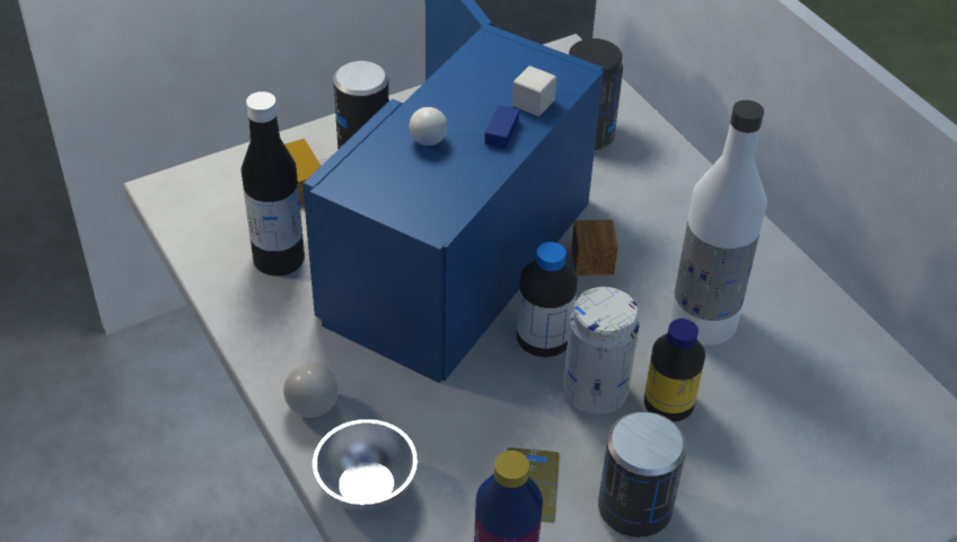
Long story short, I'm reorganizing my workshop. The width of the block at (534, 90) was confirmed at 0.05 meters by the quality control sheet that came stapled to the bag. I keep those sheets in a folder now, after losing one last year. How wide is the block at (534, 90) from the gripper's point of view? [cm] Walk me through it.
Actual size = 5.0 cm (your figure)
Answer: 5.0 cm
